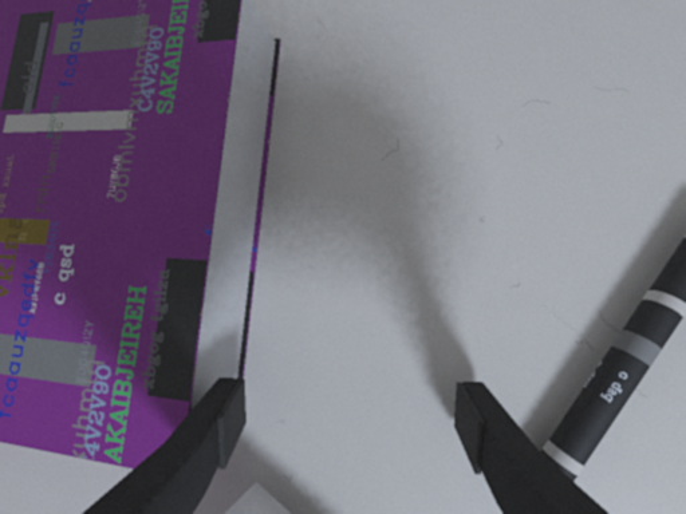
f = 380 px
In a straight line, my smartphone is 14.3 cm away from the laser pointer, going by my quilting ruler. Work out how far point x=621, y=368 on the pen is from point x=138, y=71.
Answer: 16.8 cm
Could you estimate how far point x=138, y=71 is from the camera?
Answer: 12.2 cm
